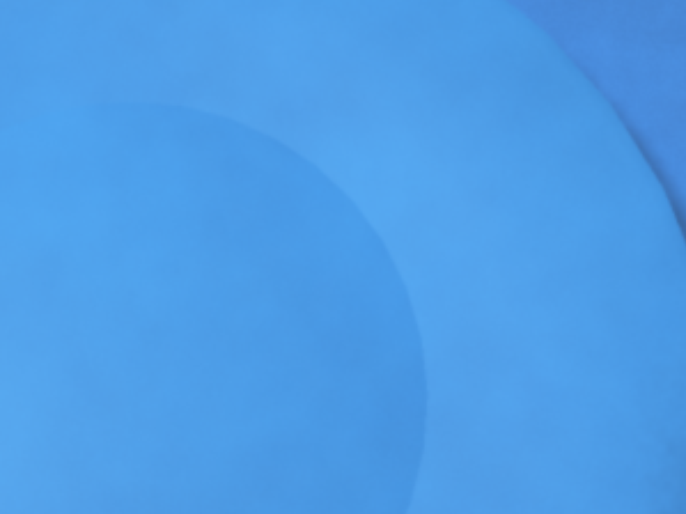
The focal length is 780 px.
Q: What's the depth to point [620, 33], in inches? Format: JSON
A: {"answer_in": 8.9}
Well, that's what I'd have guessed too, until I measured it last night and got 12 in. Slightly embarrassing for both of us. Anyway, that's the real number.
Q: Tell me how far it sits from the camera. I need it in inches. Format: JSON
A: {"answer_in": 12}
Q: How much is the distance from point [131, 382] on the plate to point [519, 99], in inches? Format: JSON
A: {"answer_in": 5.9}
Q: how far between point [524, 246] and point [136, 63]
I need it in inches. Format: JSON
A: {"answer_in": 5.6}
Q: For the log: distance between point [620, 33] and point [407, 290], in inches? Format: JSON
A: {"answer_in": 5}
